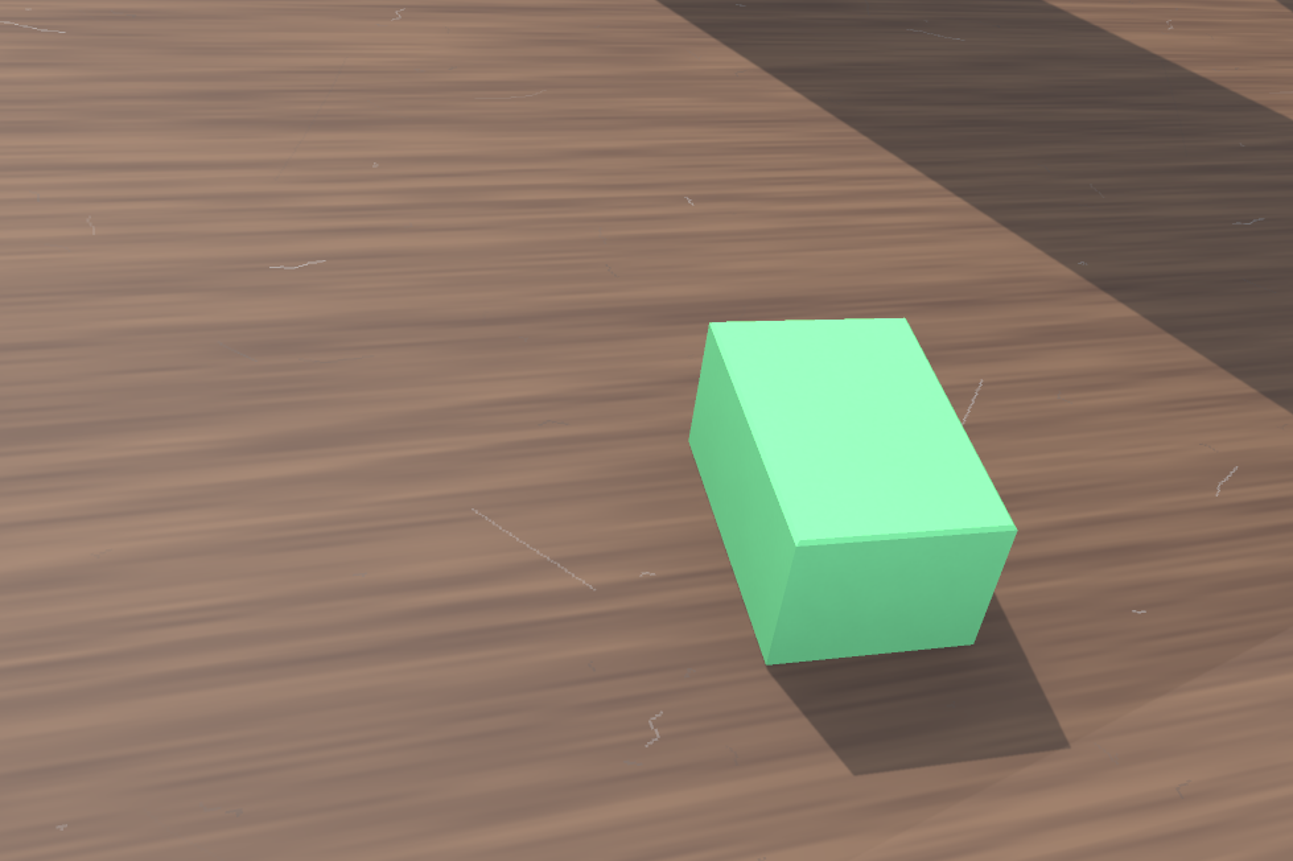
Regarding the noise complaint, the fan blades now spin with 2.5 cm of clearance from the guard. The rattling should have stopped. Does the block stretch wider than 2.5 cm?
yes
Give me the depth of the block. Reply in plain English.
The camera is separated from the block by 19.8 cm.
